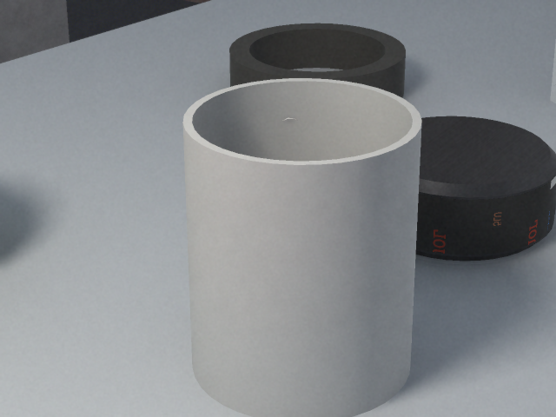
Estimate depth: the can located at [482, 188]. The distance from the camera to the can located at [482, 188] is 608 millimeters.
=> 608 millimeters
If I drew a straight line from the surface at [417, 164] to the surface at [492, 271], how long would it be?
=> 143 millimeters
